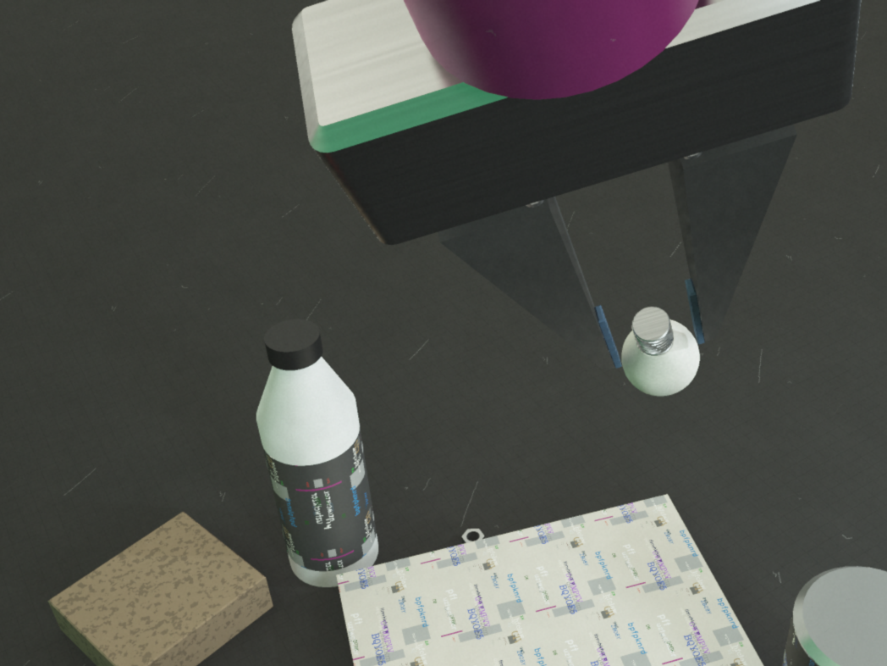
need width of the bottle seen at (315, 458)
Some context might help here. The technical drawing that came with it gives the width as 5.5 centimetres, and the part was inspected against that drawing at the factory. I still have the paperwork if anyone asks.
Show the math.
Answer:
Actual size = 5.5 cm (given)
There's nothing to calculate: the width is 5.5 cm.
